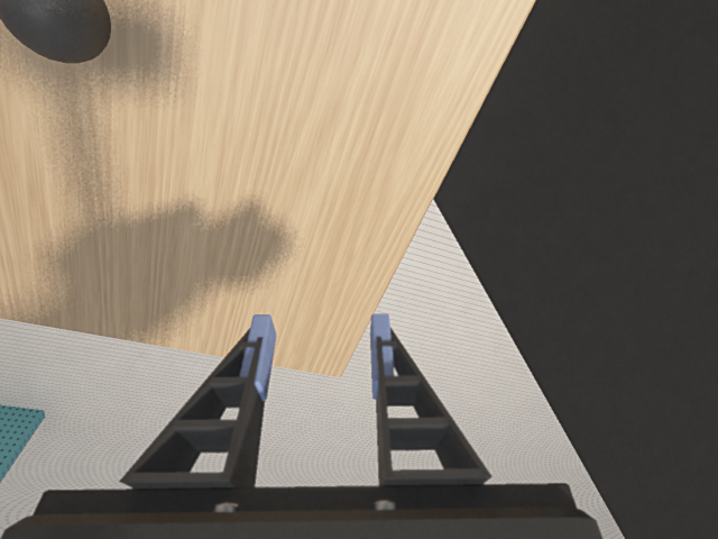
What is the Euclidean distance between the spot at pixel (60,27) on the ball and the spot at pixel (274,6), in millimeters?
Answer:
Looks like 97 millimeters.
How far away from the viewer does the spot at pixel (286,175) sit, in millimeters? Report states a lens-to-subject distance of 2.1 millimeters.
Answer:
That 2.1 millimeters doesn't fit this picture. I'd estimate 246 millimeters.
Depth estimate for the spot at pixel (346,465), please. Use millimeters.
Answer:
It's roughly 1985 millimeters from the lens.
